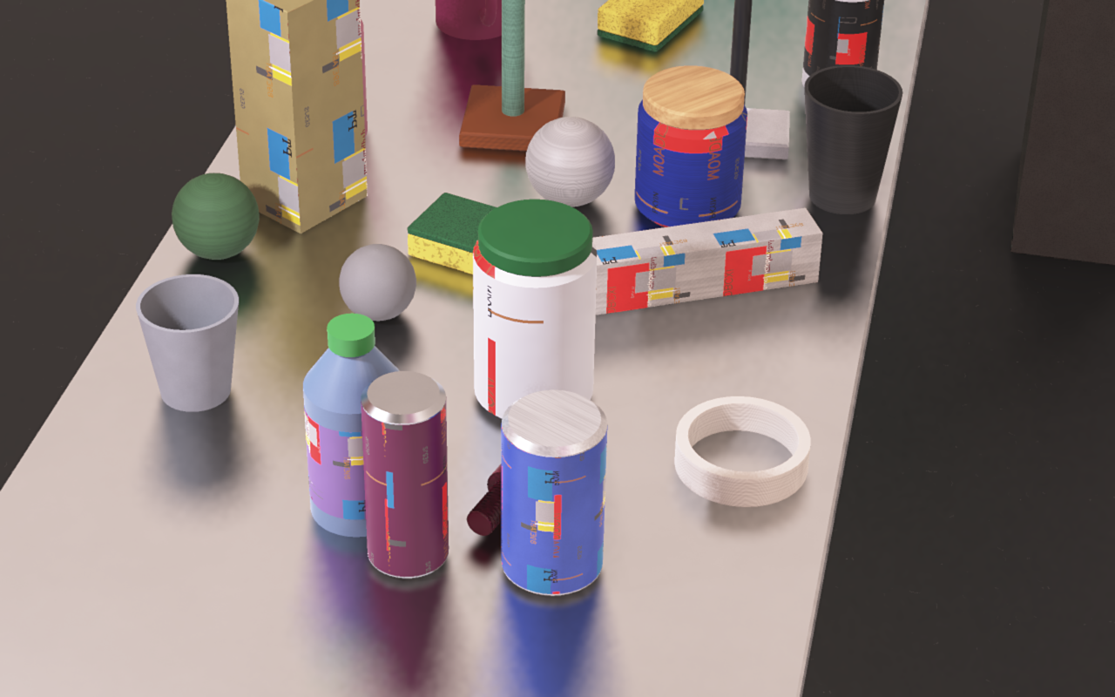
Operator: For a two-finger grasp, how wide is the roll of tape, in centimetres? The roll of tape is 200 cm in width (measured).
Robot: That 200 cm doesn't fit this picture. I'd estimate 9 cm.
